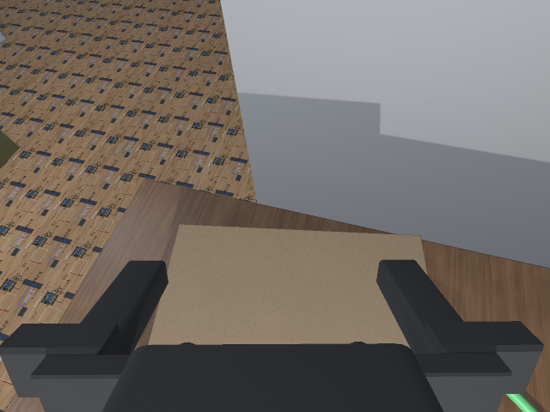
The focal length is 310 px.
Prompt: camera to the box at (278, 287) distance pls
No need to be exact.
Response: 27 centimeters

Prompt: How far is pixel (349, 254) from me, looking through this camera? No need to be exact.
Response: 28 centimeters

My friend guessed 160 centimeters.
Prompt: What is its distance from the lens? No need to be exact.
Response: 28 centimeters

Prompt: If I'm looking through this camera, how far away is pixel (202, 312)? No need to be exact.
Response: 26 centimeters

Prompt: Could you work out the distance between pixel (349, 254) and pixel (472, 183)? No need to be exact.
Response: 63 centimeters

